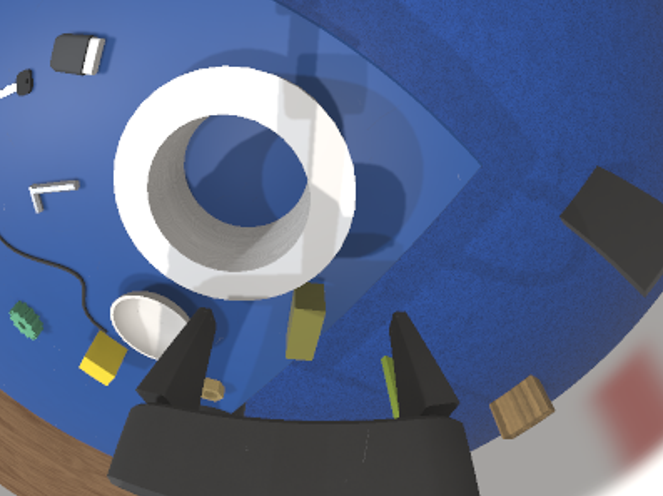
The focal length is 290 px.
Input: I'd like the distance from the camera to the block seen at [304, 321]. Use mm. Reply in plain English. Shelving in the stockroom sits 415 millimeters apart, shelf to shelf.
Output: It's roughly 188 millimeters from the lens.
